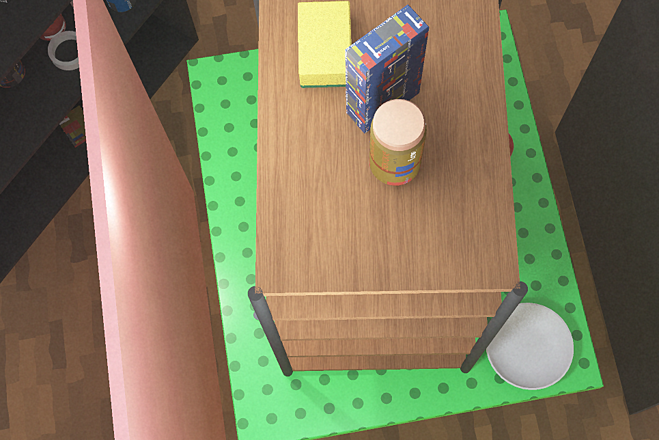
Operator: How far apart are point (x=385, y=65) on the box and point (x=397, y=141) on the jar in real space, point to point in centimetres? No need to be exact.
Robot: 9 cm
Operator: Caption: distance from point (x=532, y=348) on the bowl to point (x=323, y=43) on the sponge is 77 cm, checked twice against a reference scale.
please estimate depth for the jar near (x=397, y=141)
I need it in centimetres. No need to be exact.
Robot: 106 cm
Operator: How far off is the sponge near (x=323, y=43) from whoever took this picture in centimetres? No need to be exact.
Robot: 119 cm
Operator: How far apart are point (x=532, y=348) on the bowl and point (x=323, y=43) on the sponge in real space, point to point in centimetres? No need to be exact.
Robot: 77 cm
